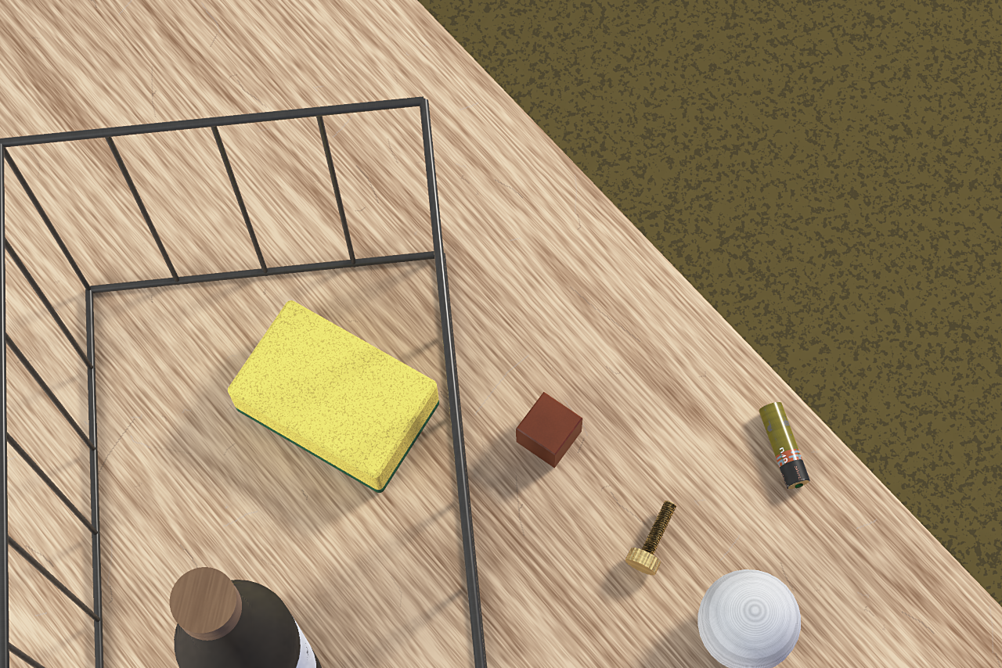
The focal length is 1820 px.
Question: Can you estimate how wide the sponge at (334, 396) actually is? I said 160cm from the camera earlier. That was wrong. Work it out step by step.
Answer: Distance ≈ 106.1 cm
Opposite edges: (303, 448), (365, 342)
Span in pixels = sqrt((365 - 303)^2 + (448 - 342)^2) = 123 px
Actual span = distance * span in pixels / focal length = 106.1 * 123 / 1820 = 7.2 cm
